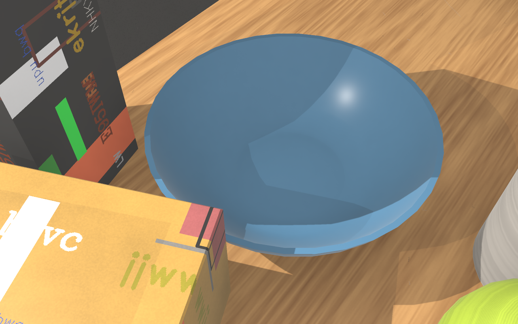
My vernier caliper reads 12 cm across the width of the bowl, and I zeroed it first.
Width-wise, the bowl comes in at 12 cm.
